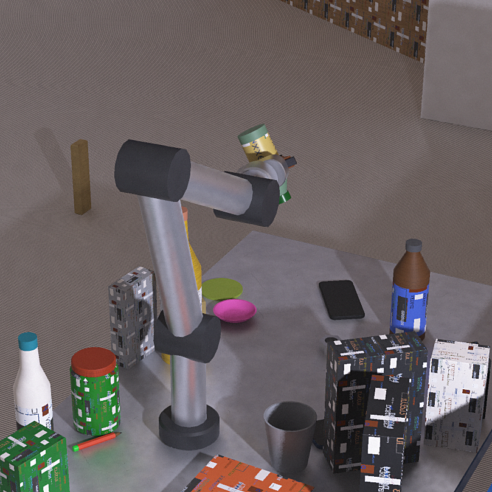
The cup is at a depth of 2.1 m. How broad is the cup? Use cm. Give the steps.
Depth ≈ 210.0 cm (your figure)
Edge pixels: (267, 440), (313, 433)
Size in pixels = √((313 − 267)² + (440 − 433)²) = 47 px
Focal length ≈ 1350 px
Physical size = depth × size in pixels / focal length = 210.0 × 47 / 1350 = 7.3 cm
